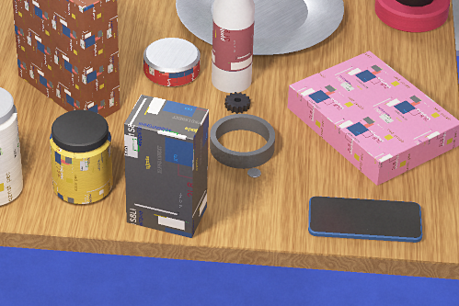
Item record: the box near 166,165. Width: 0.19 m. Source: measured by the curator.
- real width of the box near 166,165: 0.19 m
